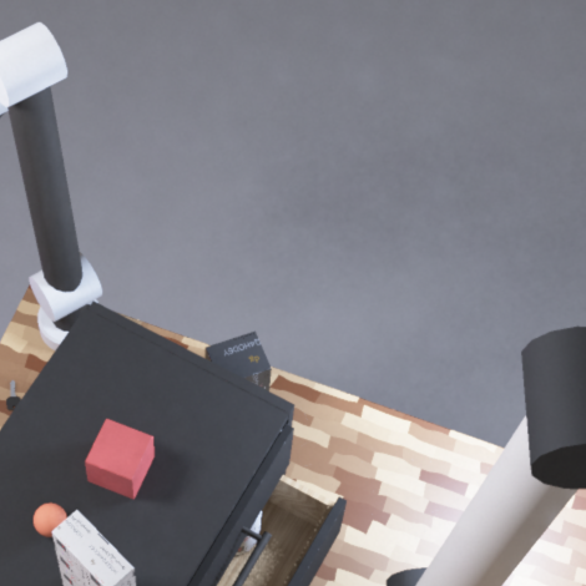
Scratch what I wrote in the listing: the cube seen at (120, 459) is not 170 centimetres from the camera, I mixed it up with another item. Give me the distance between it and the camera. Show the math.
Actual span ~ 7.2 cm
Opposite edges: (92, 447), (148, 469)
Apparent span = sqrt((148 - 92)**2 + (469 - 447)**2) = 60 px
Focal length ~ 1590 px
Depth = focal length * actual span / apparent span = 1590 * 7.2 / 60 = 190.8 cm
